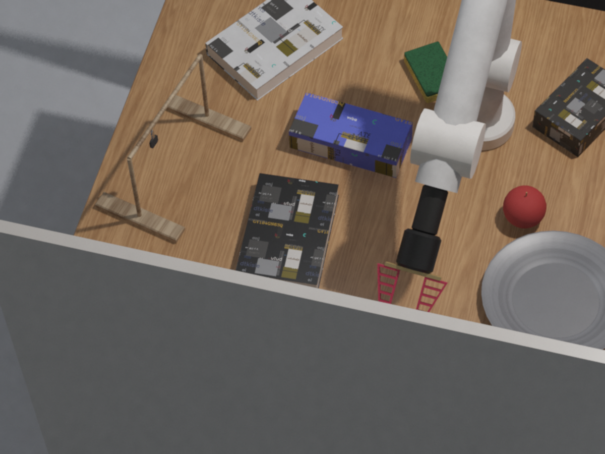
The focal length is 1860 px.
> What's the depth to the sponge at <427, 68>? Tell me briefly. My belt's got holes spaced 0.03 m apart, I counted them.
Estimated at 3.29 m.
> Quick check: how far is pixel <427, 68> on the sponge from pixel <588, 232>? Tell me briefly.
roughly 0.42 m
